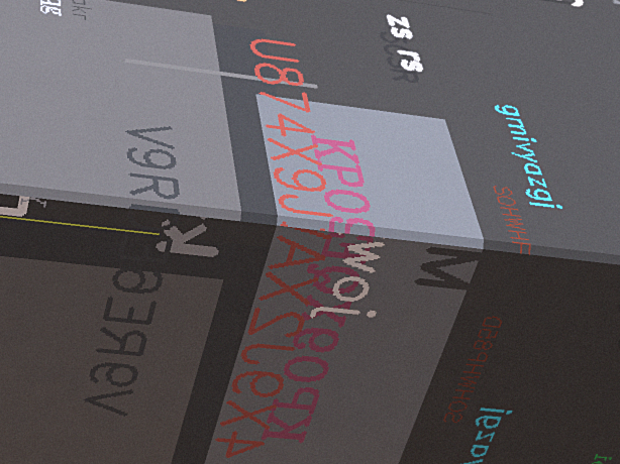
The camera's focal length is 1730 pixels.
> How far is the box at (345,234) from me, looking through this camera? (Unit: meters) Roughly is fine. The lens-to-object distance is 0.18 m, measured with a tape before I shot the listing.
0.18
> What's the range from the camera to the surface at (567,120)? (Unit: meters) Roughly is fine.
0.21
